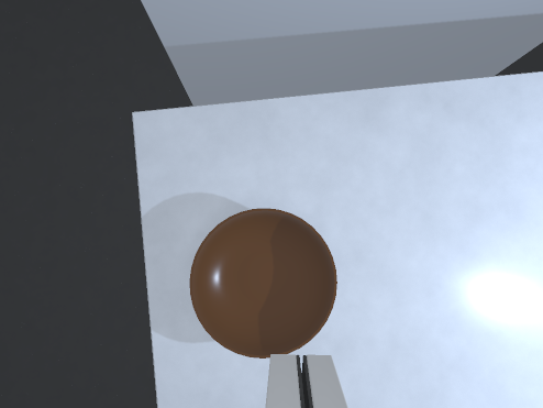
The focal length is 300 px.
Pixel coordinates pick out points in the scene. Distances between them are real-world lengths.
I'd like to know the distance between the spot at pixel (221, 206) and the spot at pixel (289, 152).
12cm
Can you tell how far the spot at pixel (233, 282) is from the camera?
38.9cm
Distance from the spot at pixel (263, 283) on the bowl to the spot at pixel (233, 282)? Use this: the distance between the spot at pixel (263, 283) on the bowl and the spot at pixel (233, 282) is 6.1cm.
6.1cm
